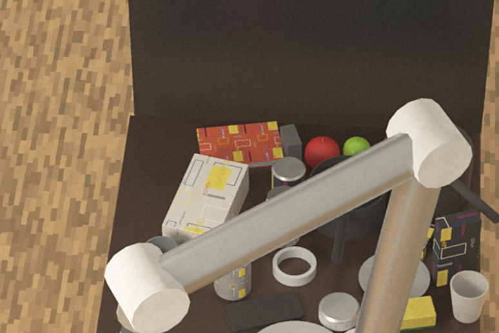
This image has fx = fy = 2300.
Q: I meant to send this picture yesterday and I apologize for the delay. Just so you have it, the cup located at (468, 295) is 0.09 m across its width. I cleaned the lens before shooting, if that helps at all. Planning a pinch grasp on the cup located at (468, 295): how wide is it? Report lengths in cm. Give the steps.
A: Actual size = 9.0 cm, as given
Answer: 9.0 cm
